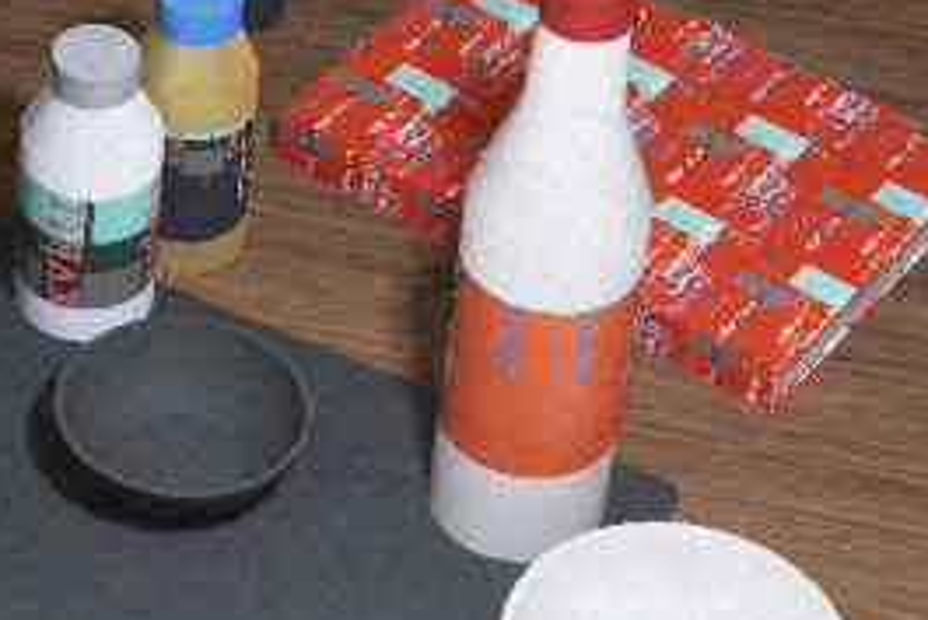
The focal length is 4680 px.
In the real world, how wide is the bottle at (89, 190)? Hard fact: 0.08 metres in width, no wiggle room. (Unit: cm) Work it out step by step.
Real size = 8.0 cm (your figure)
There's nothing to calculate: the width is 8.0 cm.
